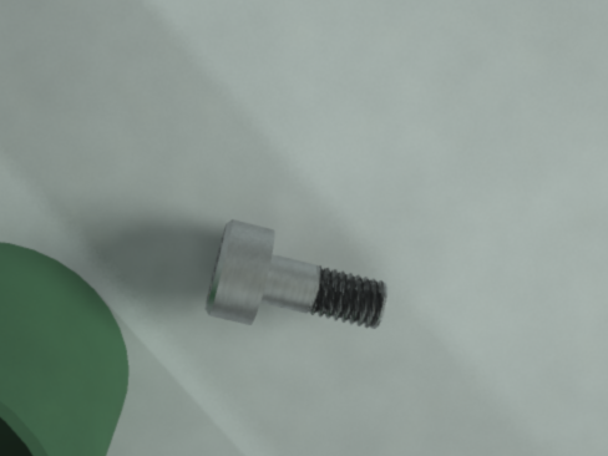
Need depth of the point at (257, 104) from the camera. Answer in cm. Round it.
21cm.
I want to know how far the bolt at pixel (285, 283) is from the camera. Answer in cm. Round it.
20cm.
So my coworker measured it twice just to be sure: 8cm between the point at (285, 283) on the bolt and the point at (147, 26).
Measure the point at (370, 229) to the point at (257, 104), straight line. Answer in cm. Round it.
5cm.
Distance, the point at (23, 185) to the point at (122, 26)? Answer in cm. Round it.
5cm.
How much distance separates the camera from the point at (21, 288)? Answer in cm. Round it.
17cm.
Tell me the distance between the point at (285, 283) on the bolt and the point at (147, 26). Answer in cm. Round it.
8cm.
